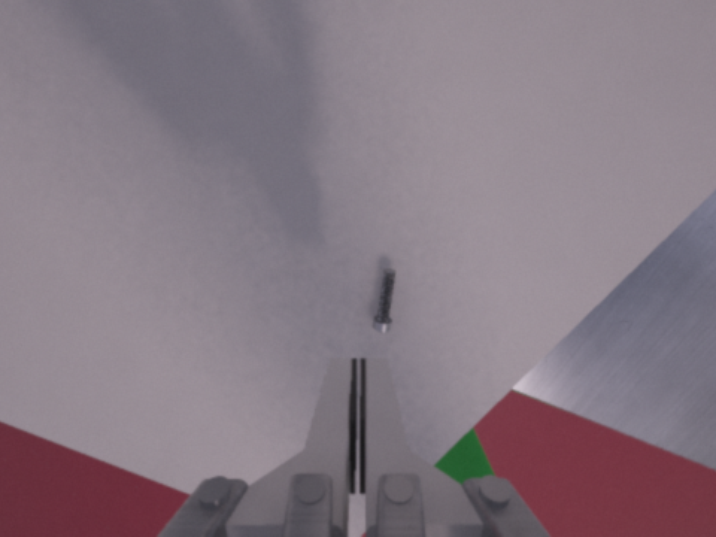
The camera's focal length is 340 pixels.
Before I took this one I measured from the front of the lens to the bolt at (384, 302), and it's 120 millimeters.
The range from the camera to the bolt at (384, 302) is 120 millimeters.
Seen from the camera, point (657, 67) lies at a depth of 102 millimeters.
